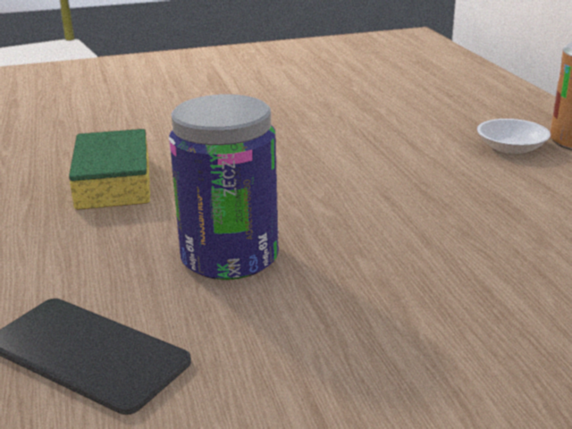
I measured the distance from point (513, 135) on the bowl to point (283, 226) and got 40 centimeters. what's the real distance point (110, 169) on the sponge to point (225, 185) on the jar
It comes to 24.1 centimeters.
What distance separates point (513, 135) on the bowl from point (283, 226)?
Using the given value, 40 centimeters.
